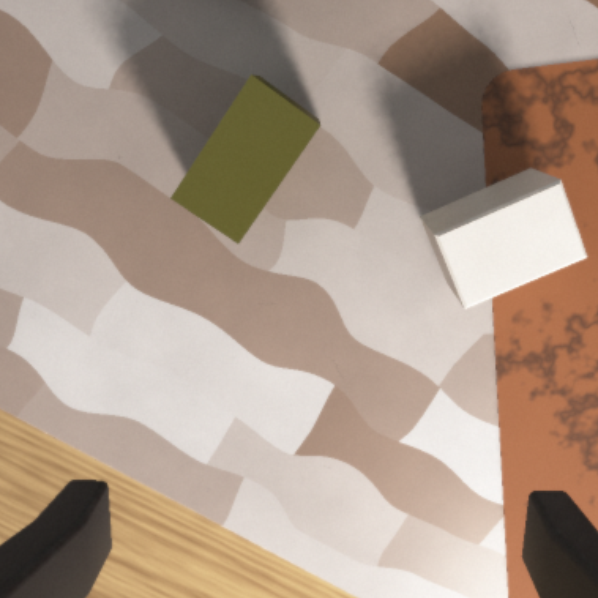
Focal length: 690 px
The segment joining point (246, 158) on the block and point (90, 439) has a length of 0.163 m.
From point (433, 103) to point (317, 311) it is 0.102 m.
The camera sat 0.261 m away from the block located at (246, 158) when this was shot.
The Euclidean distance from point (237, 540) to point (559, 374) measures 0.907 m.
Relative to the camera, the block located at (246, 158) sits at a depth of 0.261 m.
